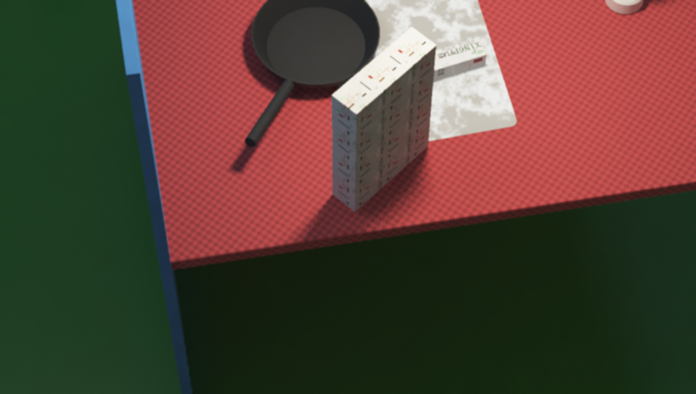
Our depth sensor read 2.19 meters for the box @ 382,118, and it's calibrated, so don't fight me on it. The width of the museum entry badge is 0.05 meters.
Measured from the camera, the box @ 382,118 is 2.19 meters away.
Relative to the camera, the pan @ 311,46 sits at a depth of 2.46 meters.
